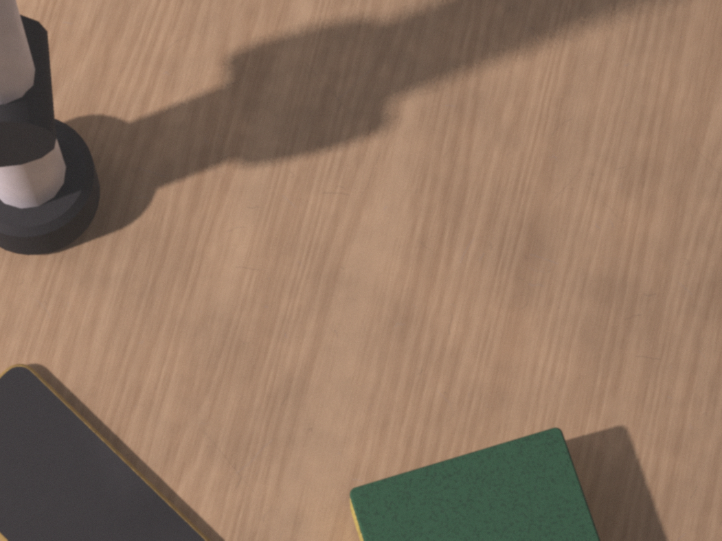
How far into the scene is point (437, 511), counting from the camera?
About 46.9 inches from the camera.
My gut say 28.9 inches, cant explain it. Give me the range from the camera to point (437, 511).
Its depth is about 46.9 inches.
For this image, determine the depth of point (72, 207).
Looks like 49.1 inches.
